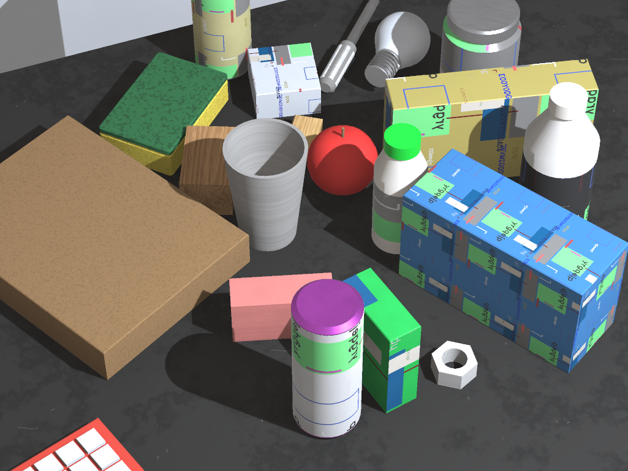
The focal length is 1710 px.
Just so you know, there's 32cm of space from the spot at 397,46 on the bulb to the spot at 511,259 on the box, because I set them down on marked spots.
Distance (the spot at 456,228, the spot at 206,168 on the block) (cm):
24
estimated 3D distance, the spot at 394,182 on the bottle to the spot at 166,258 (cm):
20
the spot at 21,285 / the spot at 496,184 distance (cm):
39
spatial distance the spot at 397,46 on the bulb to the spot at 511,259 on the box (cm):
32
